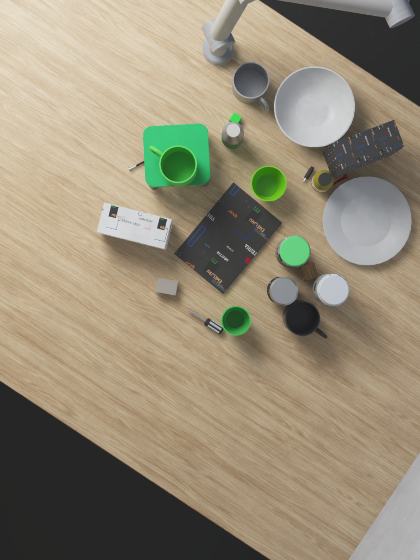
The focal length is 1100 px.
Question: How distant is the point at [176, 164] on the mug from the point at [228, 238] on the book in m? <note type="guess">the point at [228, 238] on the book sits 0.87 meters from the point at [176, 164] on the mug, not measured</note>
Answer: 0.23 meters

